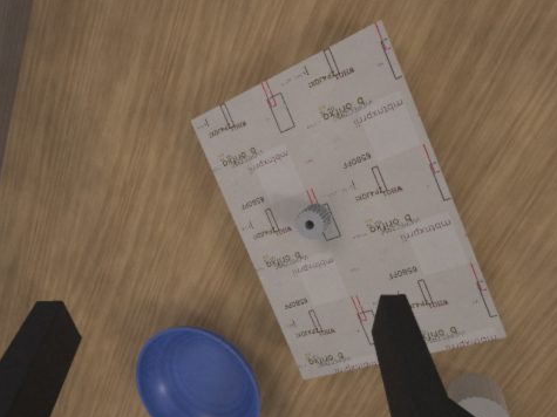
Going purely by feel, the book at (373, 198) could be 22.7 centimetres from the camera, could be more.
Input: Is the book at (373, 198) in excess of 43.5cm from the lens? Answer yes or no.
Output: No
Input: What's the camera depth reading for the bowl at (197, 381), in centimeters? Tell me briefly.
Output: The camera is separated from the bowl at (197, 381) by 41.7cm.
